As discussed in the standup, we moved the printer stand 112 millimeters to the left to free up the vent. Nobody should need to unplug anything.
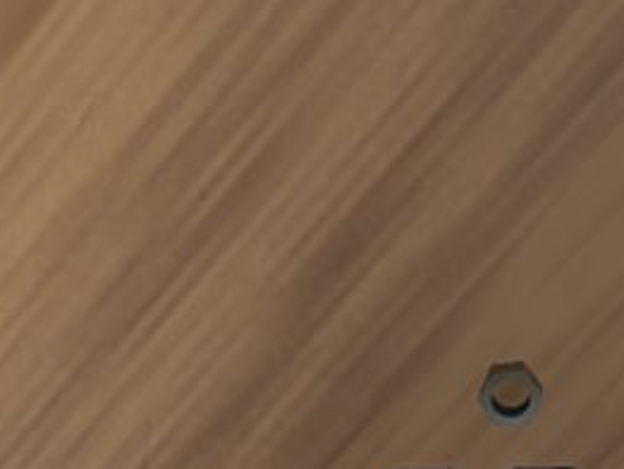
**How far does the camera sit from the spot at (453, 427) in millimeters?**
197 millimeters from the camera.

